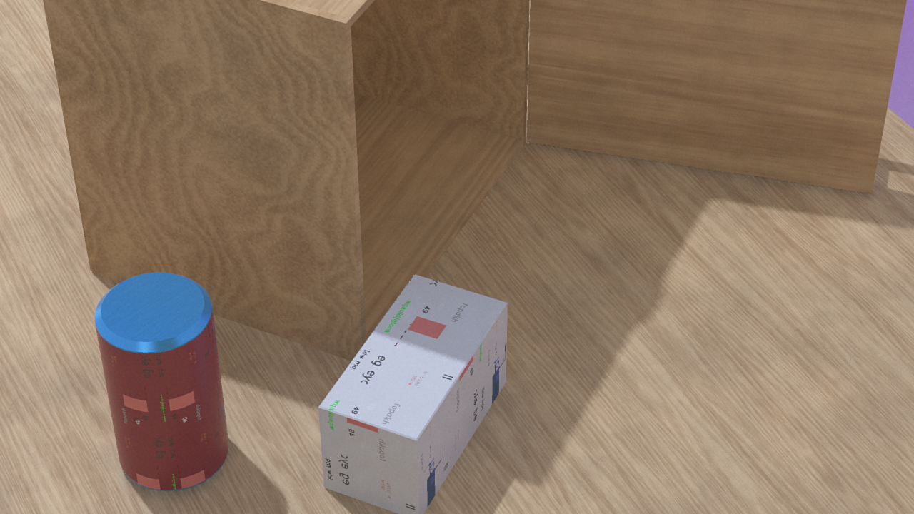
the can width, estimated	2.5 in
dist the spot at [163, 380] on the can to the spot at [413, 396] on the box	5.6 in
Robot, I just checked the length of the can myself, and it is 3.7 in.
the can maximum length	3.7 in
